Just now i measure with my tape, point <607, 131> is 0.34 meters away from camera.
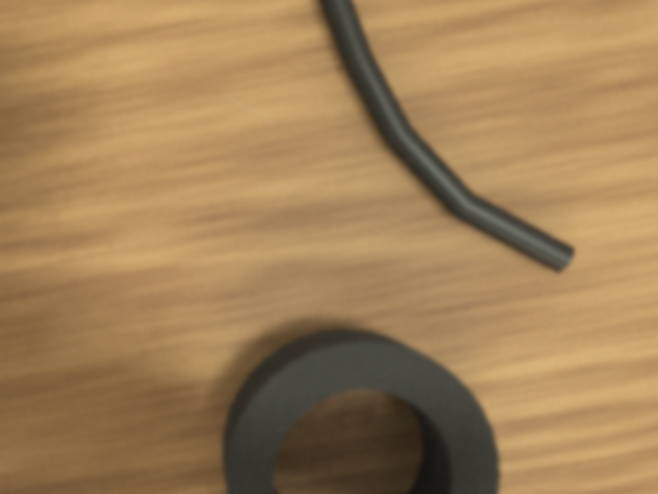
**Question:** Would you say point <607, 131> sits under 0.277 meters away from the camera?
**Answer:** No.

